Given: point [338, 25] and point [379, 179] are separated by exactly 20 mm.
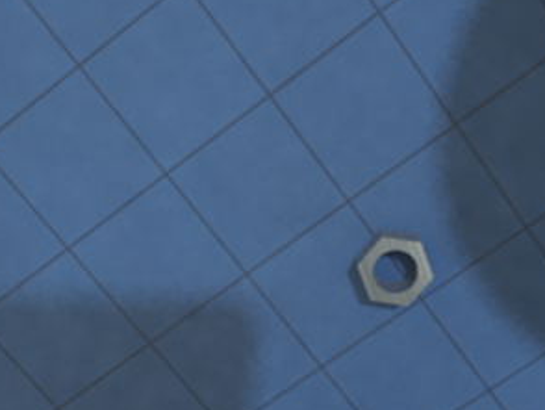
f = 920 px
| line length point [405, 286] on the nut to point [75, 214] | 45 mm |
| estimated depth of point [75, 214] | 124 mm |
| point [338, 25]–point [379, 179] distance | 20 mm |
